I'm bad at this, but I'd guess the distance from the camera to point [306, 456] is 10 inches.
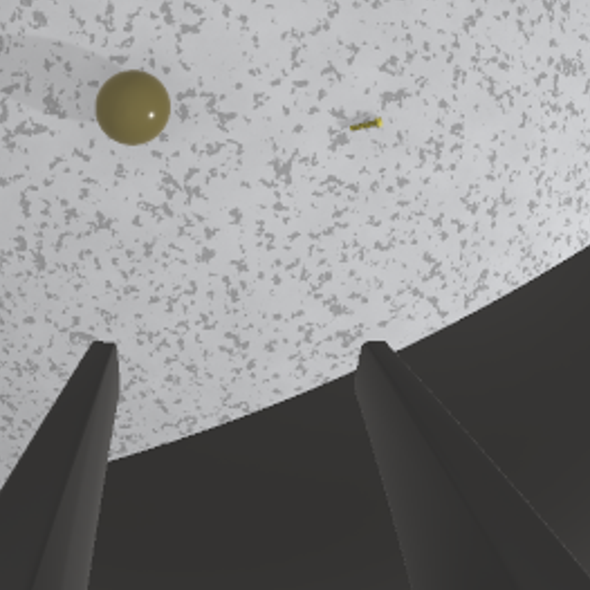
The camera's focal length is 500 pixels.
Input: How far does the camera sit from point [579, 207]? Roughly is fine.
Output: 22 inches
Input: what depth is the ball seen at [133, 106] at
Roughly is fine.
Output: 14 inches
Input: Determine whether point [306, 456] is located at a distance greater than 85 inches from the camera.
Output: no
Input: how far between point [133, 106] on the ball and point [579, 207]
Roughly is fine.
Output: 21 inches
